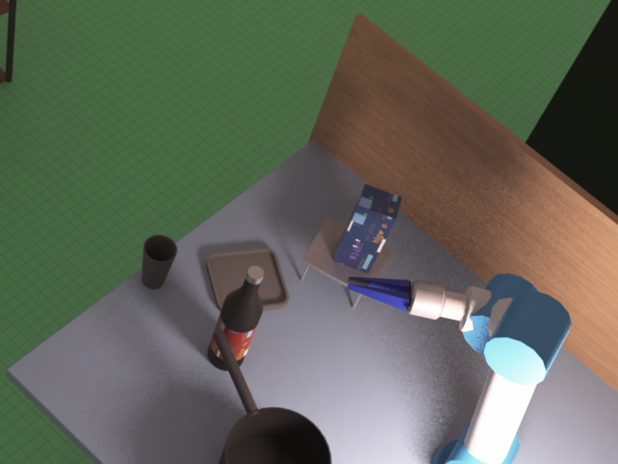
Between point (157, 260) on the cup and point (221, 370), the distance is 0.27 m.
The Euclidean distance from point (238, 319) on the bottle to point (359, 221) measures 0.33 m.
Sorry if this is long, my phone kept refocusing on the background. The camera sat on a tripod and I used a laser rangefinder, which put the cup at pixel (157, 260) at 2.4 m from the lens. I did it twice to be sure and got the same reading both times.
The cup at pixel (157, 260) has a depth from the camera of 2.4 m.
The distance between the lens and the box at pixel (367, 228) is 2.34 m.
